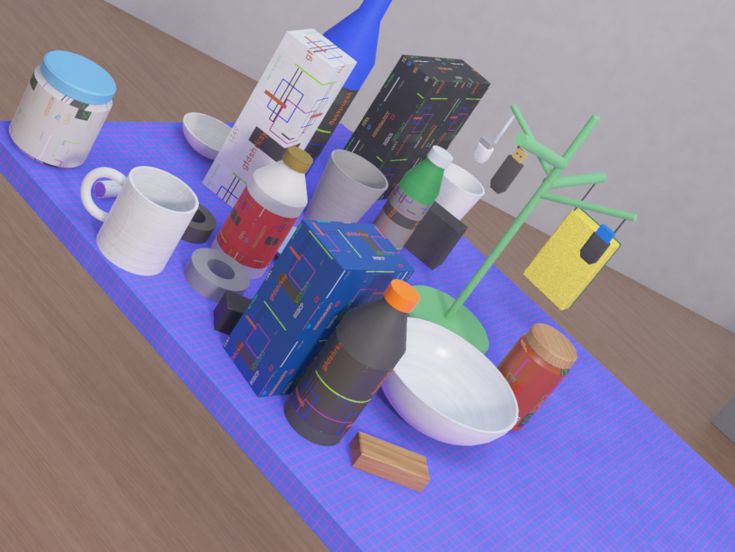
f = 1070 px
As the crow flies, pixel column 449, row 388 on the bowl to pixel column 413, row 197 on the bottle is 11 inches.
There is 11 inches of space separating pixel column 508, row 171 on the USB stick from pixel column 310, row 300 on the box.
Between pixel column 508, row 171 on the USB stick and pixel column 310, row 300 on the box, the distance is 11 inches.
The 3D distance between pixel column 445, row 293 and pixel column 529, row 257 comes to 119 inches.
